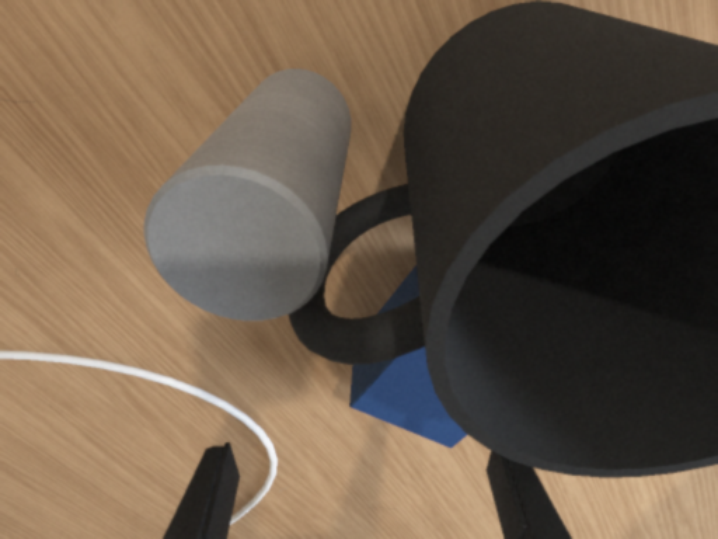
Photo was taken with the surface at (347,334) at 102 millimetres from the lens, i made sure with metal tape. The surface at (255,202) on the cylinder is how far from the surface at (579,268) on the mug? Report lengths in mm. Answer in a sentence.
In the real scene, the surface at (579,268) on the mug and the surface at (255,202) on the cylinder are separated by 114 millimetres, point to point.
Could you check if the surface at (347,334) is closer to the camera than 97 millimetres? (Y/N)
N
